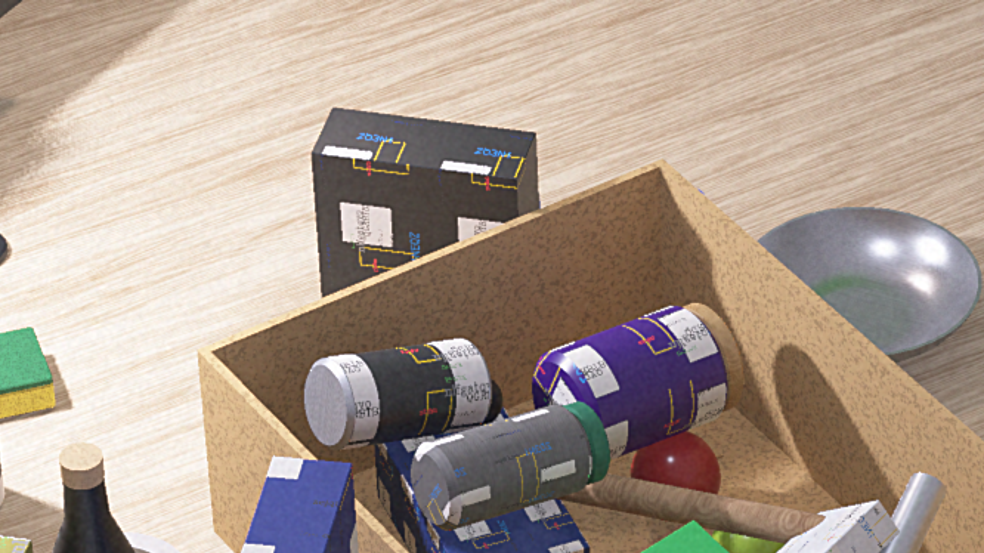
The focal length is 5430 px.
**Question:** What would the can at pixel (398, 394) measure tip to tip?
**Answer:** 0.13m

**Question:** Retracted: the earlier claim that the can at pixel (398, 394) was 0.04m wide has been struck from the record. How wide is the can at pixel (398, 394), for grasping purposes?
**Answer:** 0.06m

